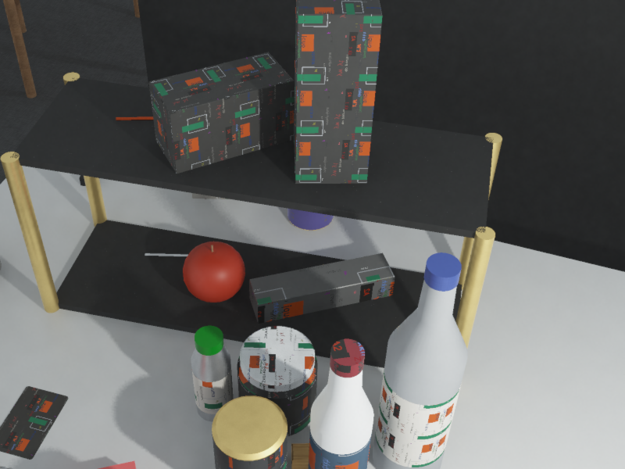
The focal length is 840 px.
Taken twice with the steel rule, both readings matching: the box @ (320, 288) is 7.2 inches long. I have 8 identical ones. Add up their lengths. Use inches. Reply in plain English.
That comes to 57.6 inches.

